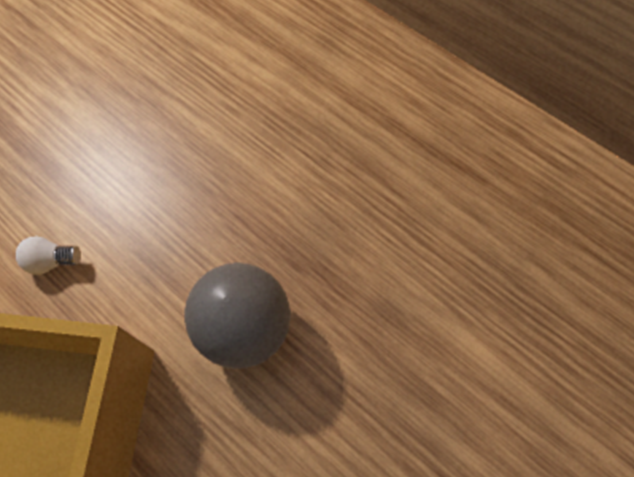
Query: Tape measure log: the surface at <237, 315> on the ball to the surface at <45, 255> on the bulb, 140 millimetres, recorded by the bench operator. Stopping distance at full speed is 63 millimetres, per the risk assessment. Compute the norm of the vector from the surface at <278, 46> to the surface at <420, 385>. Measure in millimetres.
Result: 243
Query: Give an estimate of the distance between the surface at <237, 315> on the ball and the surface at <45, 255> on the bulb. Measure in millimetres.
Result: 140
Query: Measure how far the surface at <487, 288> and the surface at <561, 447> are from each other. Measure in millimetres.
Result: 91
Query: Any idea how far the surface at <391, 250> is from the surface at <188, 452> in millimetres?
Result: 162
